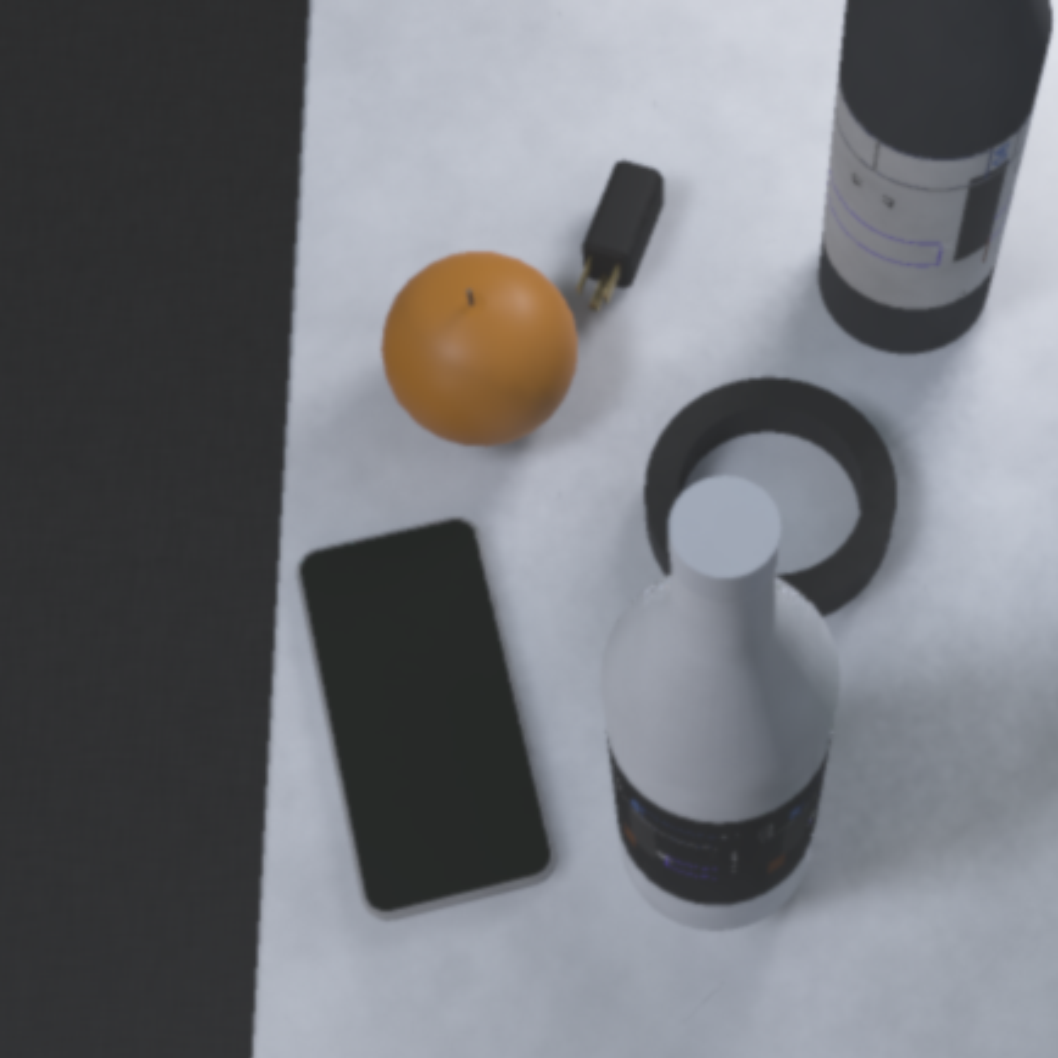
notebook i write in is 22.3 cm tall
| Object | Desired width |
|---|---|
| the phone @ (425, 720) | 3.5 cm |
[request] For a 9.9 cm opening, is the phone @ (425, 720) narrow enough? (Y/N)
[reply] Y
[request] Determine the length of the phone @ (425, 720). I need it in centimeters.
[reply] about 15.9 cm
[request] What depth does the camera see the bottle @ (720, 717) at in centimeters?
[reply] about 64.7 cm
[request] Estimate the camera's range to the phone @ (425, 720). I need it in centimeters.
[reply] about 86.5 cm
